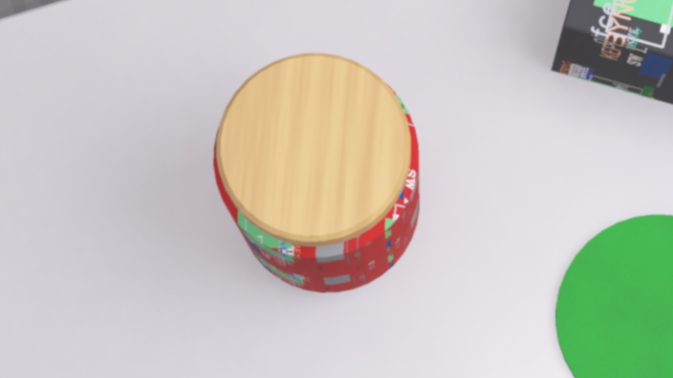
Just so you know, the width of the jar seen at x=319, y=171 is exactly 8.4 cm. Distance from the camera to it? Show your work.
True span = 8.4 cm (from the question)
Edges: (214, 172), (419, 172)
Span in the image = 419 - 214 = 205 px
Focal length ≈ 1690 px
Distance from the camera = focal length * true span / span in the image = 1690 * 8.4 / 205 = 69.2 cm
